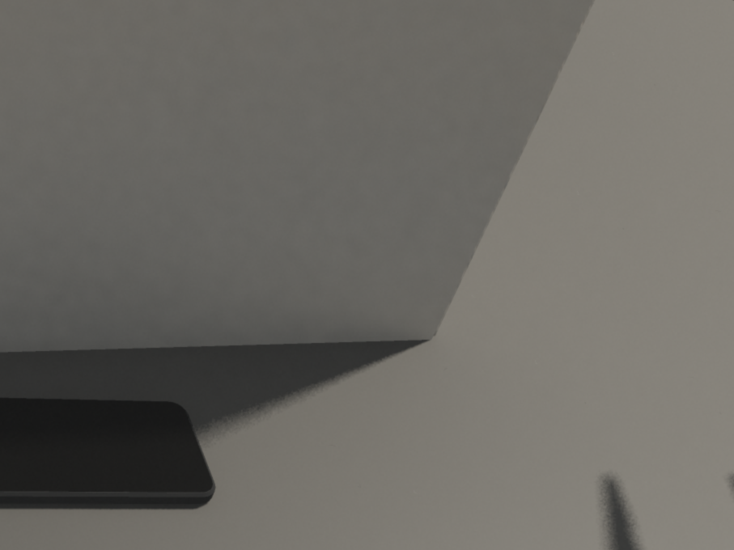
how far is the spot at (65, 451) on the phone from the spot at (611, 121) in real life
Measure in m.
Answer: About 0.58 meters
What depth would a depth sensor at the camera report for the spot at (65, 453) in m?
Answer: About 1.3 meters
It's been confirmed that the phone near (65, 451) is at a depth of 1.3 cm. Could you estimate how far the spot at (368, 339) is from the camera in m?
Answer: About 1.47 meters
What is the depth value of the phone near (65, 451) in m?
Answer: It looks closer to 1.3 meters, so I'd double-check that 1.3 cm.
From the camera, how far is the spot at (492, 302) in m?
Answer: About 1.54 meters
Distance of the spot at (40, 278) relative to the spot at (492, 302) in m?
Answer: About 0.32 meters
